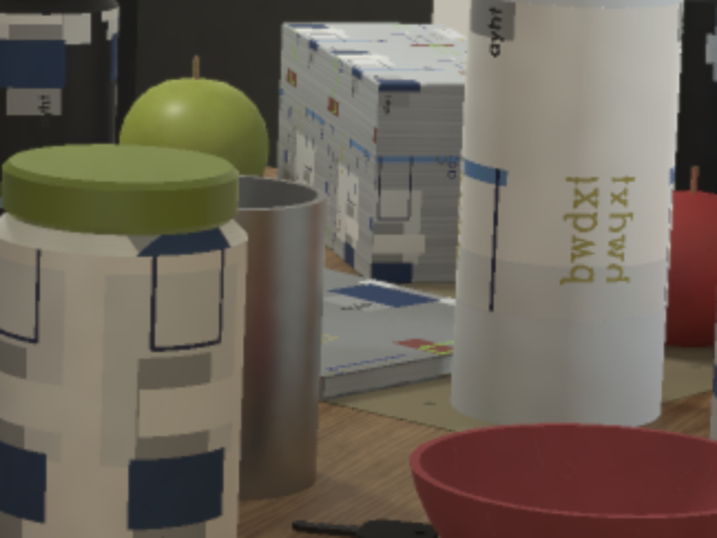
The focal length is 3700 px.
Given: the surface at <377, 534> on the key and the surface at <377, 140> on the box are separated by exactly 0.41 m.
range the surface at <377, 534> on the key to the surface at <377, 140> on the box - 0.41 m
